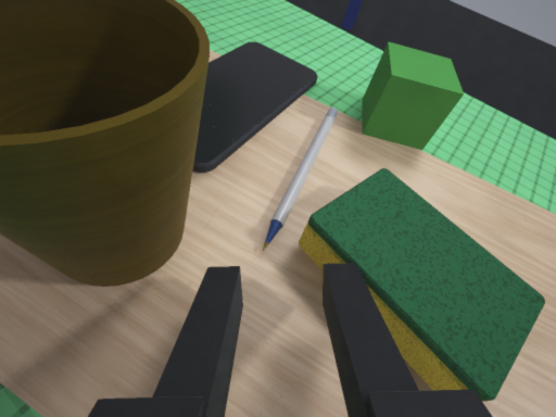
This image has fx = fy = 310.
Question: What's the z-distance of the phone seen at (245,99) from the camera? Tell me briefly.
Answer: 9in.

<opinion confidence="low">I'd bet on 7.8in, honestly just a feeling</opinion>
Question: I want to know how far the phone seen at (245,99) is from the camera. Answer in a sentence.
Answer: The camera is 9in from the phone seen at (245,99).

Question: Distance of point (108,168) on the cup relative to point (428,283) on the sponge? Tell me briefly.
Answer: Somewhere around 5.3in.

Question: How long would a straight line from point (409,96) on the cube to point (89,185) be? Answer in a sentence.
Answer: I get 8.1in.

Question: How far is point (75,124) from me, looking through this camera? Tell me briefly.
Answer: 5.5in from the camera.

